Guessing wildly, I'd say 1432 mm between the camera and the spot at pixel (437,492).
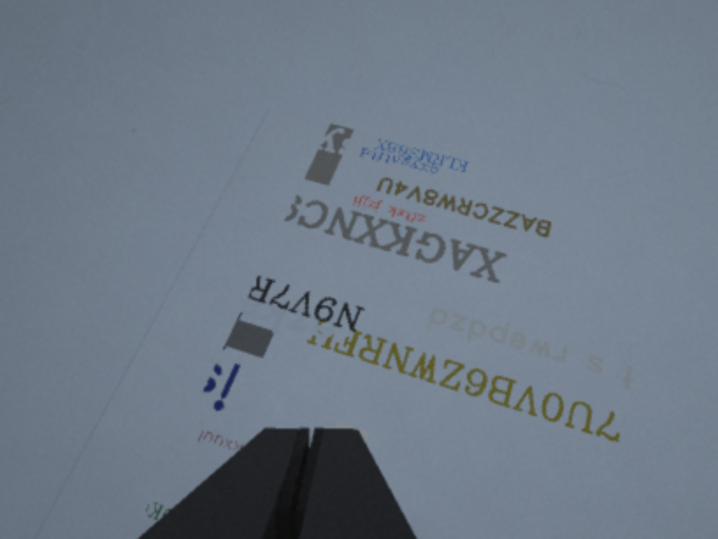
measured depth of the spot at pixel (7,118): 258 mm
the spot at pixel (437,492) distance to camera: 178 mm
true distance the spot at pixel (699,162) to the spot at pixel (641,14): 91 mm
